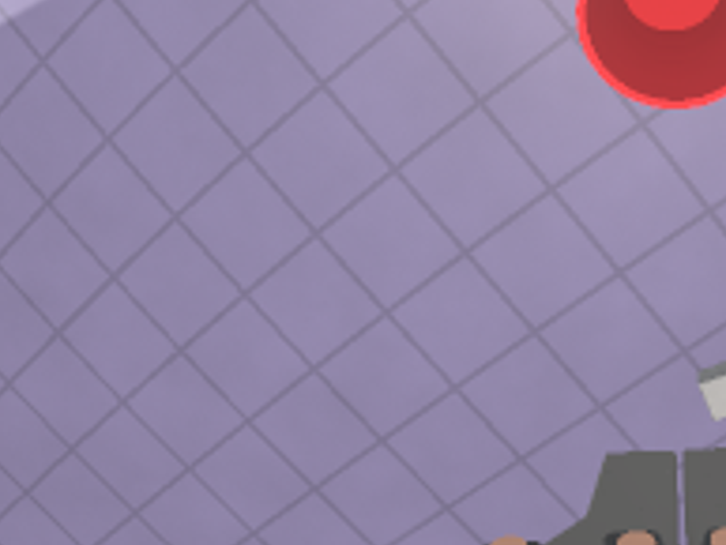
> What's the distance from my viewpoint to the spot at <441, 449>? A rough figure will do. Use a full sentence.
The range from the camera to the spot at <441, 449> is 54 cm.
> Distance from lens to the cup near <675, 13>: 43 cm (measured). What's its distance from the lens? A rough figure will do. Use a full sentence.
The range from the camera to the cup near <675, 13> is 43 cm.
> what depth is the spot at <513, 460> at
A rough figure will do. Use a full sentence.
The z-distance from the camera to the spot at <513, 460> is 53 cm.
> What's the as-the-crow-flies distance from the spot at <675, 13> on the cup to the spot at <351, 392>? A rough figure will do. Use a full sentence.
As the crow flies, the spot at <675, 13> on the cup to the spot at <351, 392> is 23 cm.
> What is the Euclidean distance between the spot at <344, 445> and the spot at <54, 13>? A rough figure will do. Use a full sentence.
Going straight from the spot at <344, 445> to the spot at <54, 13> covers 25 cm.
